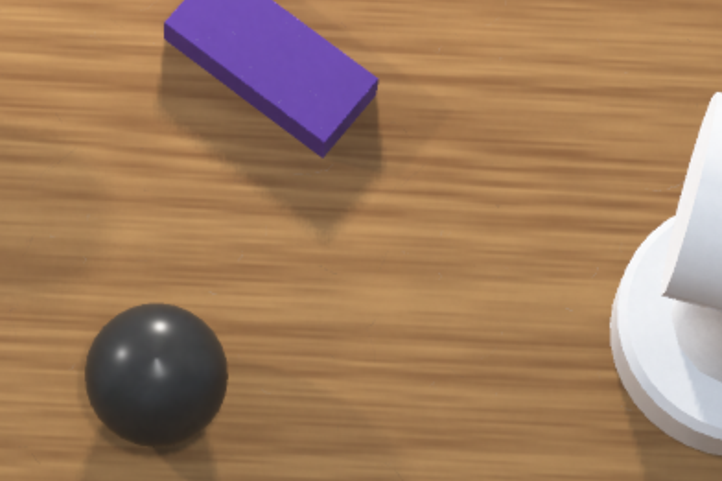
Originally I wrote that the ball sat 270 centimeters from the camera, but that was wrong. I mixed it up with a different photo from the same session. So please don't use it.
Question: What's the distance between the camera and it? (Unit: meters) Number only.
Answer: 1.38

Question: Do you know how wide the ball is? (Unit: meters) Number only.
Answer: 0.07

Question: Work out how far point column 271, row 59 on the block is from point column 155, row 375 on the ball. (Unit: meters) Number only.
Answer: 0.18

